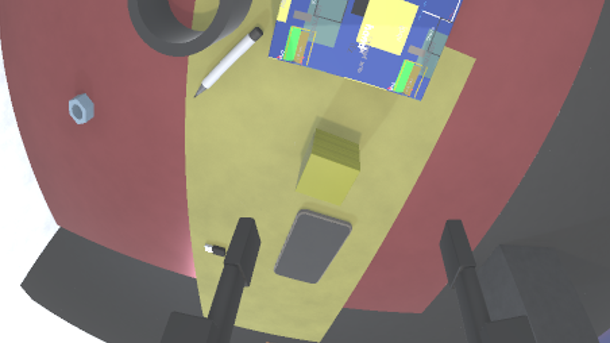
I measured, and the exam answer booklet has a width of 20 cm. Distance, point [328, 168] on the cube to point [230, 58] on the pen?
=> Roughly 13.1 cm
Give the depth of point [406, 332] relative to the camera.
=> Roughly 189 cm
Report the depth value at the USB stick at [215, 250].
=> Roughly 42.4 cm
